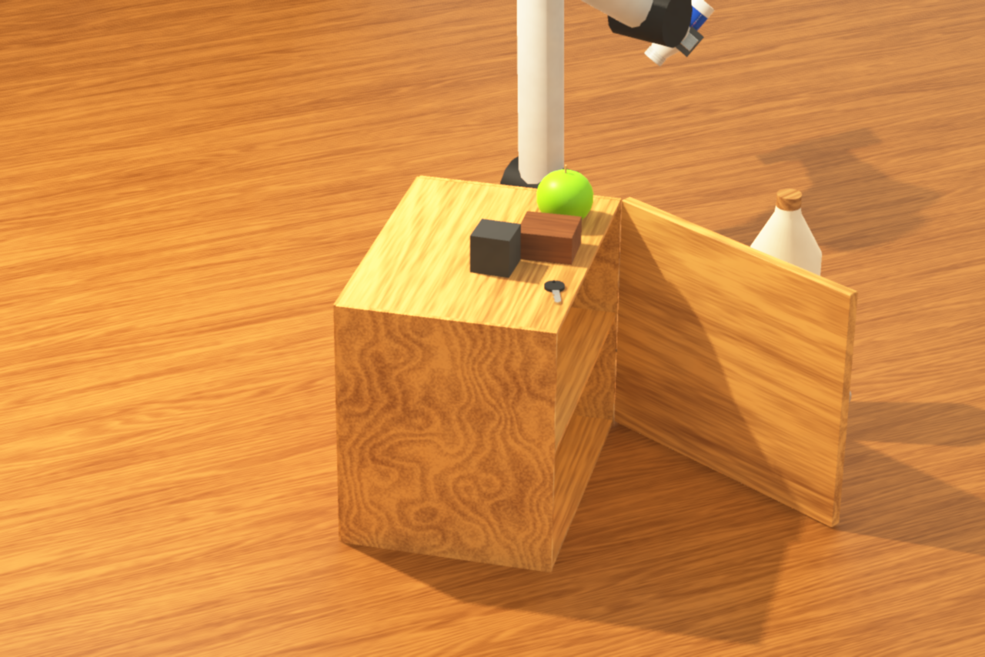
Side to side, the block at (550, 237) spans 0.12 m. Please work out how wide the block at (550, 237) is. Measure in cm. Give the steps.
Real size = 12.0 cm, as given
Answer: 12.0 cm
